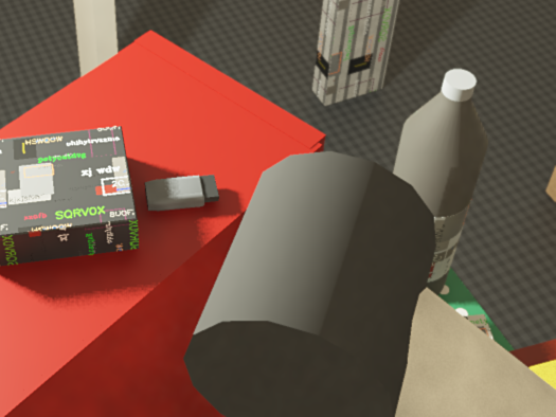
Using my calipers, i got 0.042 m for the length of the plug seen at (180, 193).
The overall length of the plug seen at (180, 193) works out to 0.042 m.
